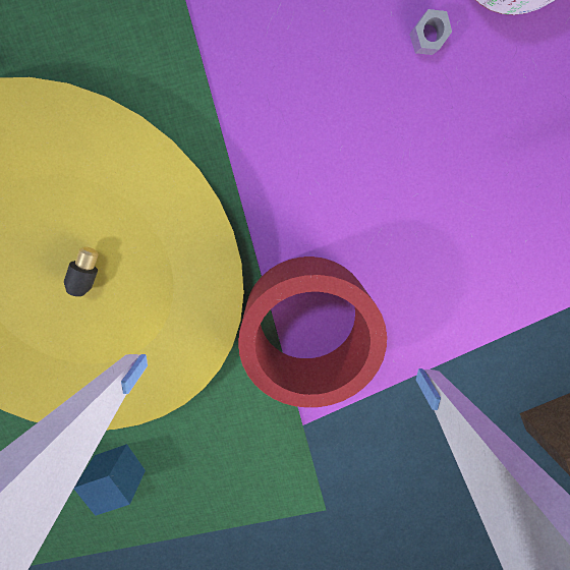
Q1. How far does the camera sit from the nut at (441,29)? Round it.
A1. 20 centimetres.

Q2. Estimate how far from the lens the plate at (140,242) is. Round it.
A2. 24 centimetres.

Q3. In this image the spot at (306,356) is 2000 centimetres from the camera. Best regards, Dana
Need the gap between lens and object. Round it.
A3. That 2000 centimetres doesn't fit this picture. I'd estimate 28 centimetres.

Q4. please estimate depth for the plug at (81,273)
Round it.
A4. 23 centimetres.

